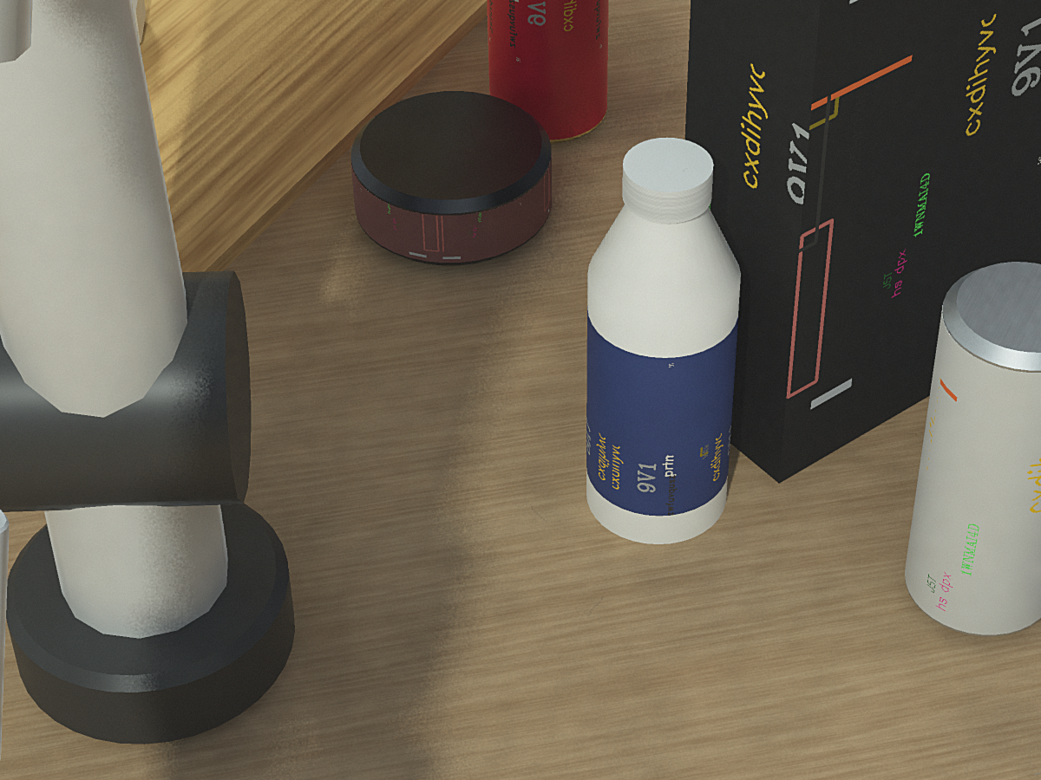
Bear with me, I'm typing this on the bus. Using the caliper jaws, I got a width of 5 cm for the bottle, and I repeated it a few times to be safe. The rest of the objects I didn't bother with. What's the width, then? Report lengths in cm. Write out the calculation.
Physical size = 5.0 cm (your figure)
Answer: 5.0 cm
